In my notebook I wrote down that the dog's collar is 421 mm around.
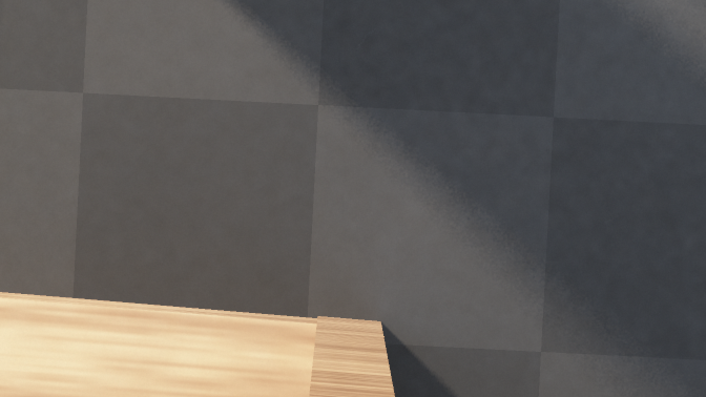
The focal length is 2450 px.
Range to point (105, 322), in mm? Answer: about 529 mm
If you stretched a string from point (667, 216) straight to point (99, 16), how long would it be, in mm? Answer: about 133 mm
